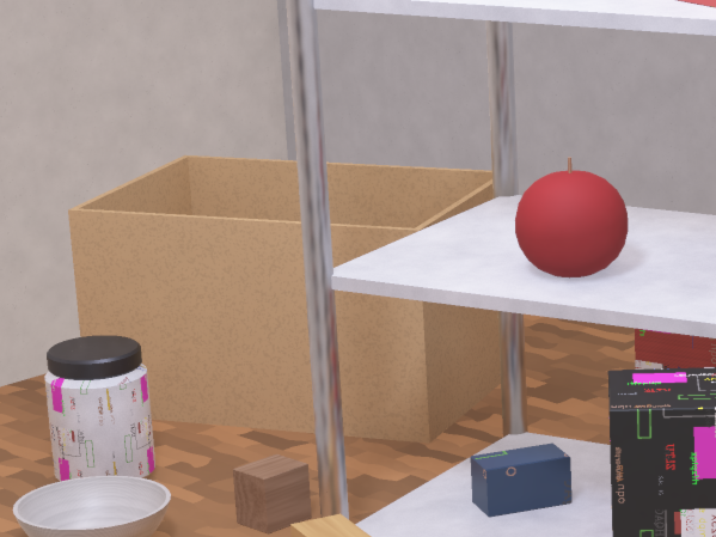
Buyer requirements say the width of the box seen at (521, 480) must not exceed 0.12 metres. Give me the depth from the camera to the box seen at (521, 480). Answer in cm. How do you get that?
Physical size ~ 4.4 cm
Edge pixels: (516, 448), (526, 510)
Size in pixels = sqrt((526 - 516)**2 + (510 - 448)**2) = 63 px
Focal length ~ 2550 px
Depth = focal length * physical size / size in pixels = 2550 * 4.4 / 63 = 178.1 cm
